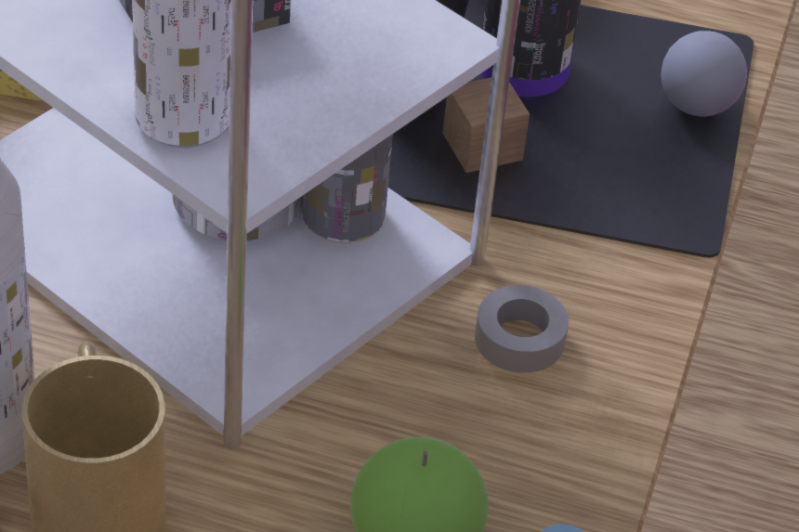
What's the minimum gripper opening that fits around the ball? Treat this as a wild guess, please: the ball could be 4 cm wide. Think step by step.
Depth ≈ 151.2 cm
Opposite edges: (661, 73), (746, 73)
Size in the image = 746 - 661 = 85 px
Focal length ≈ 2280 px
Real size = depth · size in the image / focal length = 151.2 · 85 / 2280 = 5.6 cm
